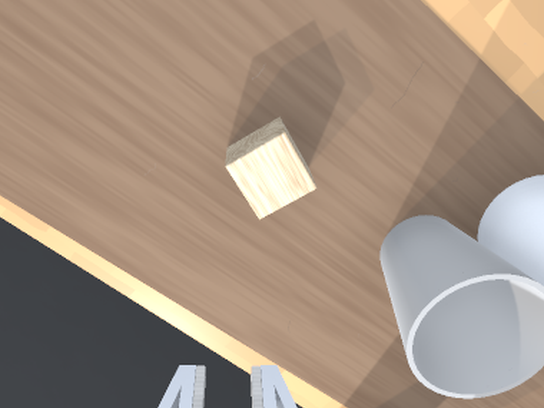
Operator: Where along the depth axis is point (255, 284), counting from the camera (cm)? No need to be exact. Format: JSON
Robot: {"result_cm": 34}
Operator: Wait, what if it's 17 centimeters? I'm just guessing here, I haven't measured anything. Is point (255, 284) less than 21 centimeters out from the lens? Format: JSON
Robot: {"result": false}
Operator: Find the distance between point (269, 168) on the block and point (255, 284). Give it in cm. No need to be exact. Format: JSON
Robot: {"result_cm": 11}
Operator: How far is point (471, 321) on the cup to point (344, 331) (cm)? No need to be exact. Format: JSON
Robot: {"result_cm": 9}
